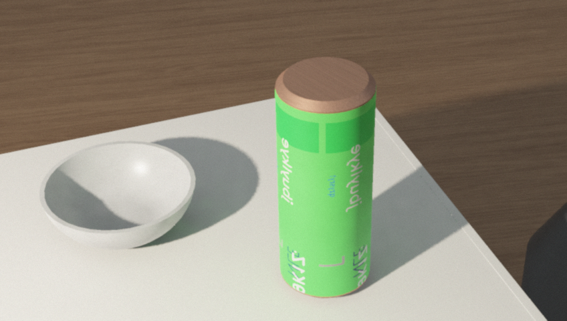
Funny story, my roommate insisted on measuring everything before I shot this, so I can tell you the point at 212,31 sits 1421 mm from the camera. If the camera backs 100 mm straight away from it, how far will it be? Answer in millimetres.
1521
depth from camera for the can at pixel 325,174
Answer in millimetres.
515
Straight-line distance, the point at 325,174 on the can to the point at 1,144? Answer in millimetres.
778
